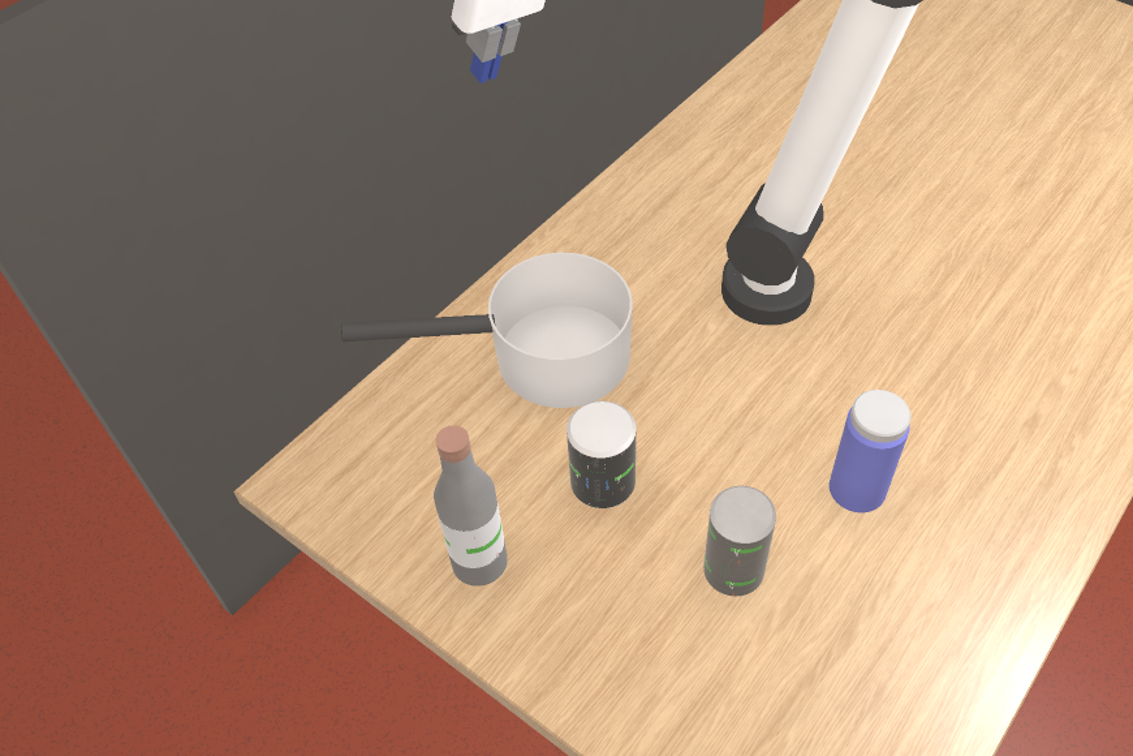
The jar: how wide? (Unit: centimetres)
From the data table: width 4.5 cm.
4.5 cm
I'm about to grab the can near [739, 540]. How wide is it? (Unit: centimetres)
about 4.5 cm
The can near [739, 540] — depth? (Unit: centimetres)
about 76.7 cm
